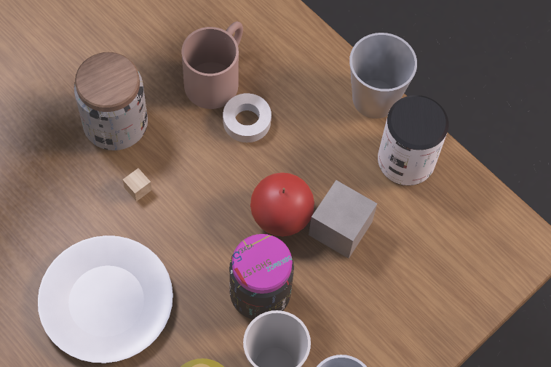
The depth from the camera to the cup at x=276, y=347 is 1.4 metres.
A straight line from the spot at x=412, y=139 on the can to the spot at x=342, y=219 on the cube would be 0.13 metres long.
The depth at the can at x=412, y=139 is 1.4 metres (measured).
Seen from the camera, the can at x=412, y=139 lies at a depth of 1.4 metres.
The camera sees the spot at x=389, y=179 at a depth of 1.49 metres.
